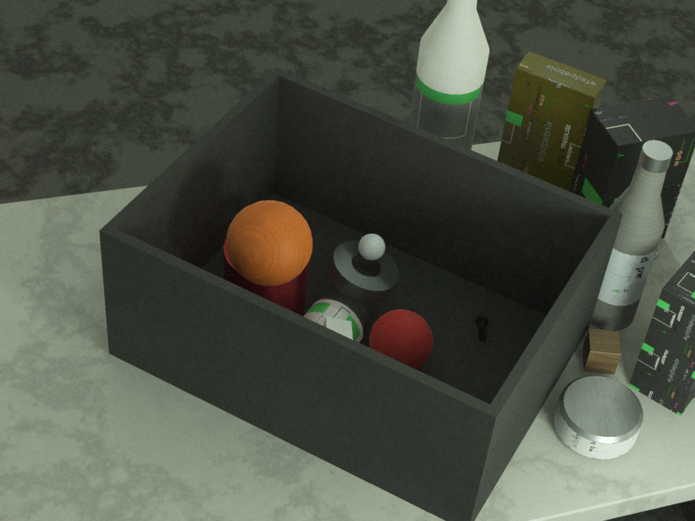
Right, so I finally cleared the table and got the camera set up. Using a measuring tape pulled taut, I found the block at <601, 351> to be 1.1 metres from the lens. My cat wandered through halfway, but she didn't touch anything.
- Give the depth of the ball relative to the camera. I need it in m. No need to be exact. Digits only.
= 1.1
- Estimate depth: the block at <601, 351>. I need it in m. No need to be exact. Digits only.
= 1.1
